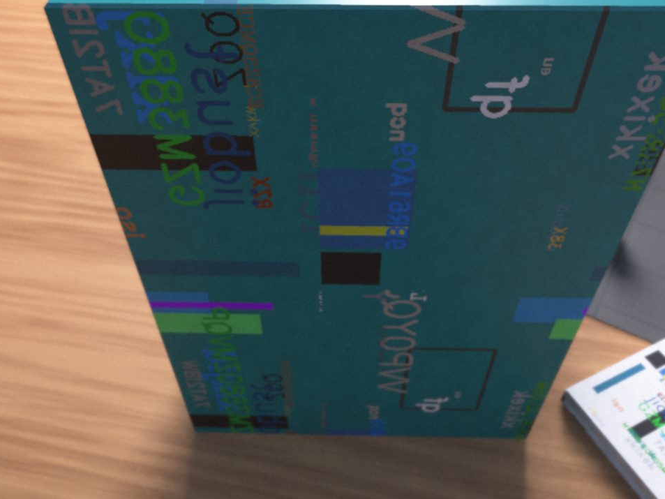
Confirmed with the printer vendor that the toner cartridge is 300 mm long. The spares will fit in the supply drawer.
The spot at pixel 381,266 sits 212 mm from the camera.
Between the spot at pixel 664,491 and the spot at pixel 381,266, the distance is 168 mm.
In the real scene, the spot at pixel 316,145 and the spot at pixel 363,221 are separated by 32 mm, point to point.
